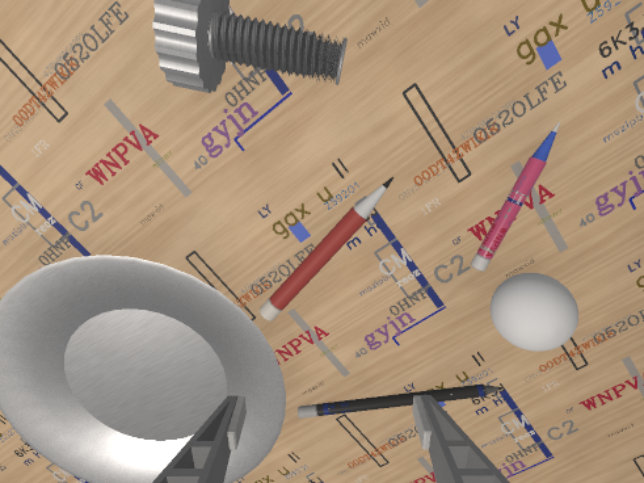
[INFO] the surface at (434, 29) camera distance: 7.1 in.
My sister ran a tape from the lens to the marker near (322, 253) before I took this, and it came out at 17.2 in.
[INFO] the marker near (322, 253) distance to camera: 17.2 in.
